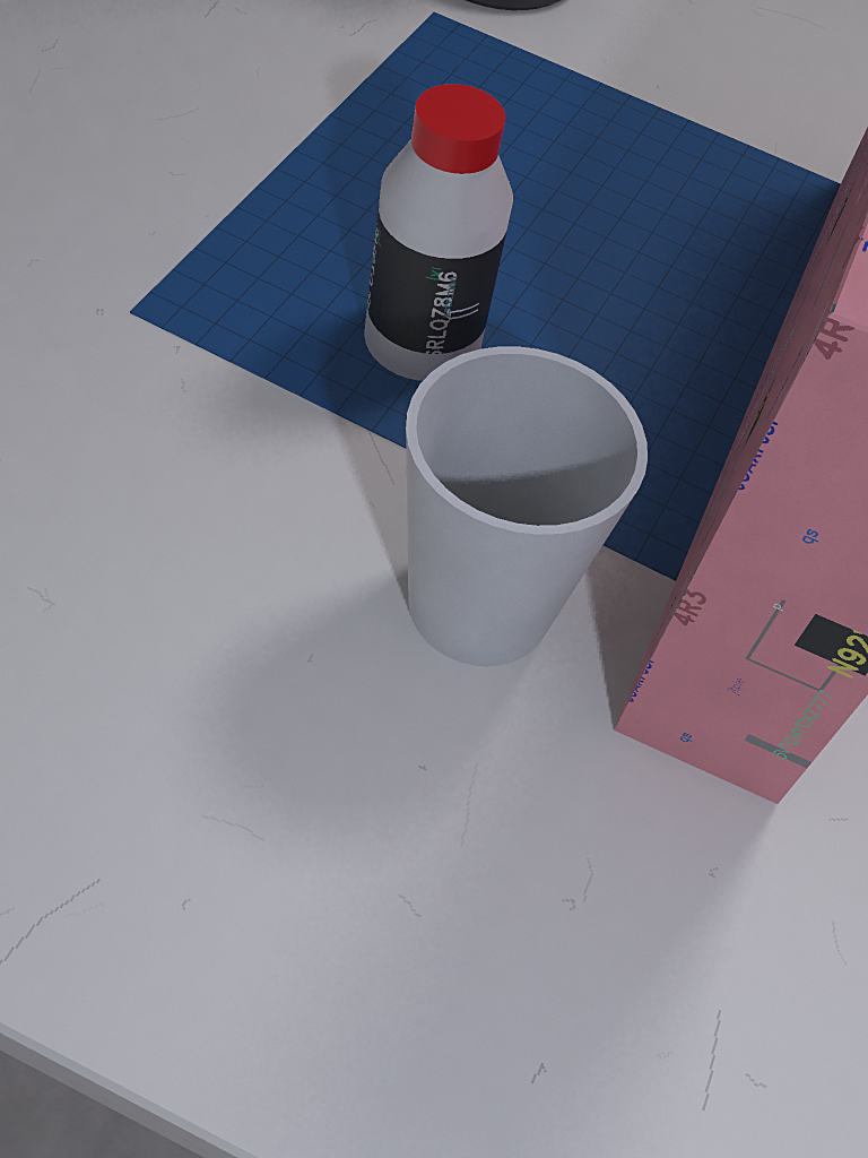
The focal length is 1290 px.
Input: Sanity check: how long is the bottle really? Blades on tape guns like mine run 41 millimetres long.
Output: 110 millimetres
